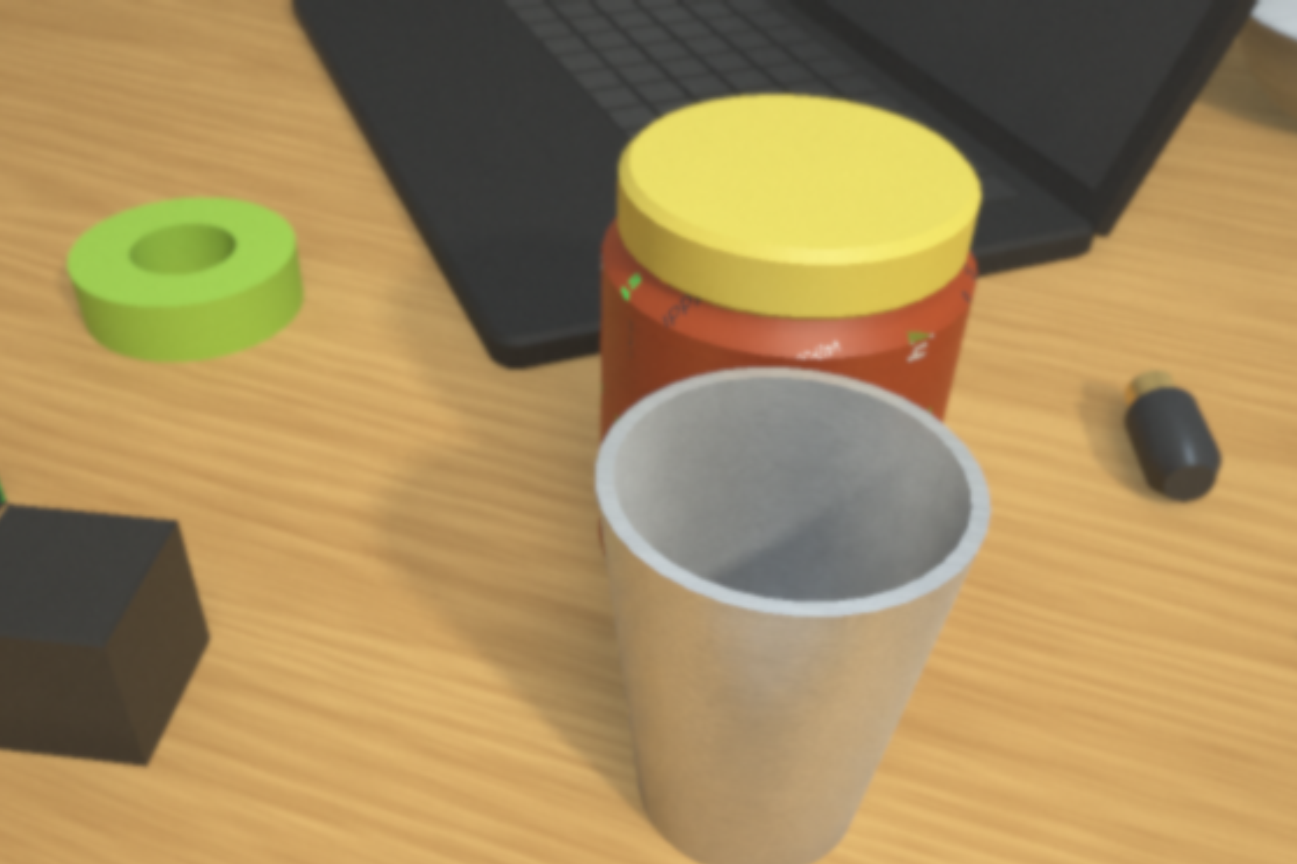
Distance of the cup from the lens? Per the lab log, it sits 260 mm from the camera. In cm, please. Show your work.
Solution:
Distance = 26.0 cm, as given
Answer: 26.0 cm
